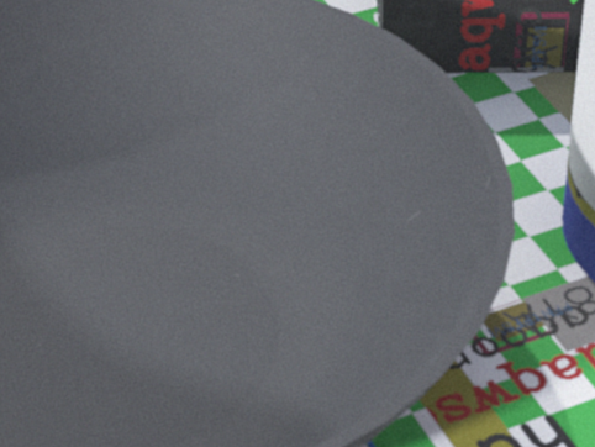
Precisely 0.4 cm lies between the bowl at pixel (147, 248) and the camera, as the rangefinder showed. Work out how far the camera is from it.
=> Roughly 0.4 m. The 0.4 cm figure must have the wrong number or unit.
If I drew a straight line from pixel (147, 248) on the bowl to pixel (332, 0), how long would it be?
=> About 0.115 m apart.
